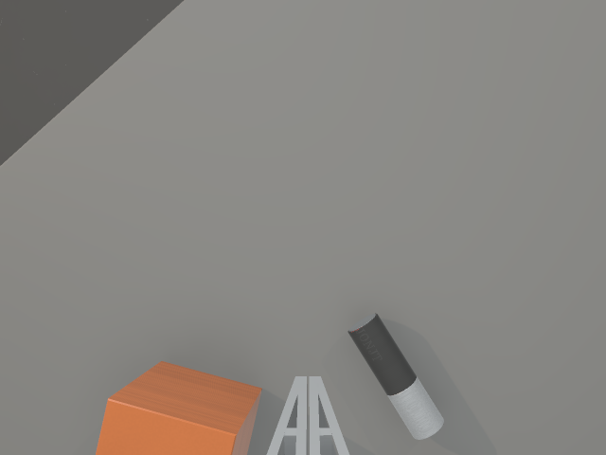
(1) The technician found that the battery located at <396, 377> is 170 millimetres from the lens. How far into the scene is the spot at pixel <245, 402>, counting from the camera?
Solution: 171 millimetres
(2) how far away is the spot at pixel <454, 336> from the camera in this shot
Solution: 181 millimetres
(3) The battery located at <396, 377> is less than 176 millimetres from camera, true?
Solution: yep
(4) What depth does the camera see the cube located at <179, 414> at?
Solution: 150 millimetres
